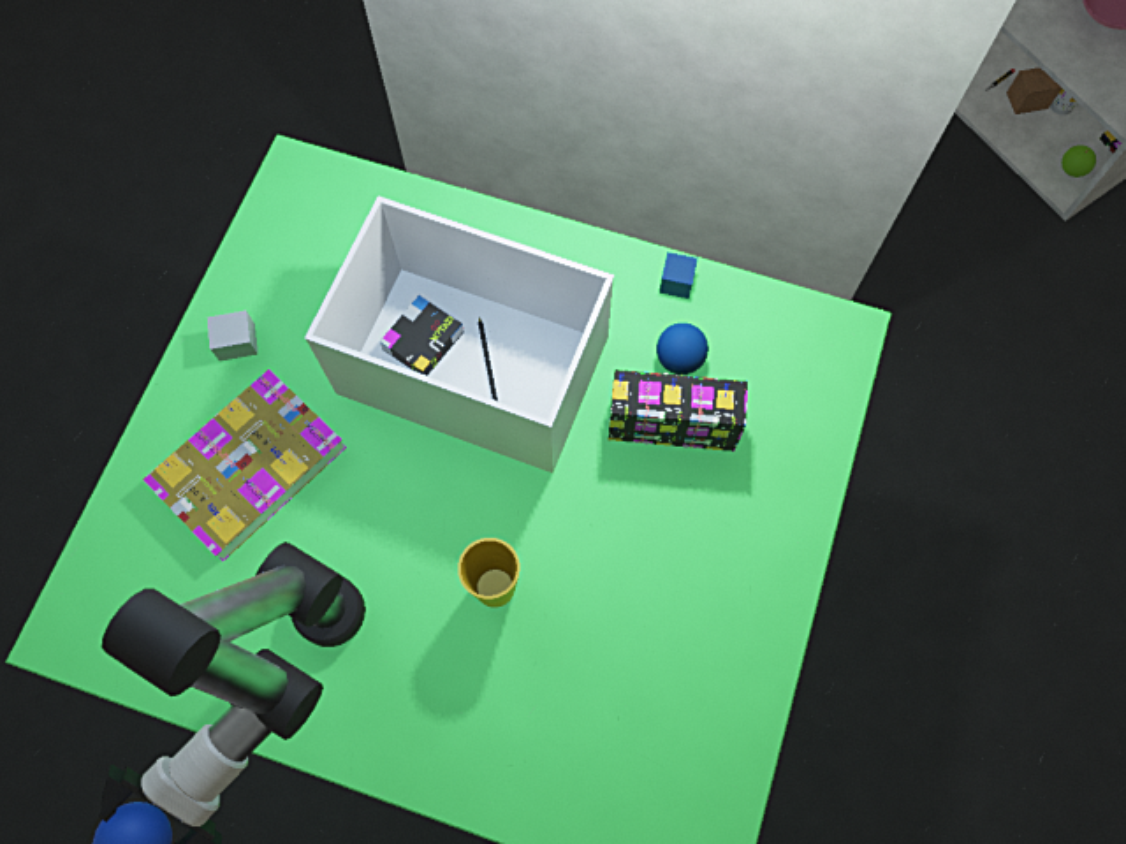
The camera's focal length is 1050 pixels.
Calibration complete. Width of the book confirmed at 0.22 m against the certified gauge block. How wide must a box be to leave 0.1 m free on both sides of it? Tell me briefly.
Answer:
That would be 0.42 m.
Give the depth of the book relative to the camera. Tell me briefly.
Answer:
That's 1.42 m.
